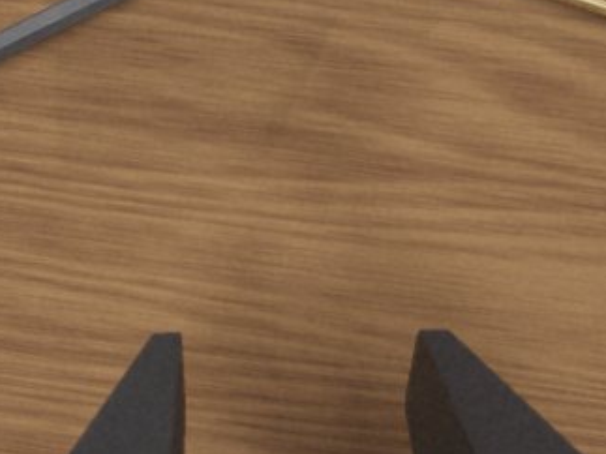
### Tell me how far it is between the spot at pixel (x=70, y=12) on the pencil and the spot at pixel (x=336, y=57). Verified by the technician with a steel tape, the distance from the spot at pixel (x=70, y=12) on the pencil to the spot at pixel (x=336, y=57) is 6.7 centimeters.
6.7 centimeters

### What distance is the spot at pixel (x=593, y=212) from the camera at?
19.7 centimeters

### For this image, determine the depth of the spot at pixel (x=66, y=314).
19.4 centimeters

